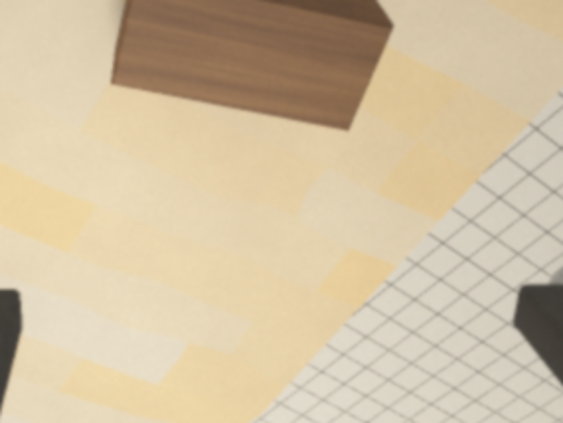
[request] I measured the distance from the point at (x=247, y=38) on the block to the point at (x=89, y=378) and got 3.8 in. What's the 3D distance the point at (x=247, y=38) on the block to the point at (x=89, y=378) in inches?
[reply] 3.8 in
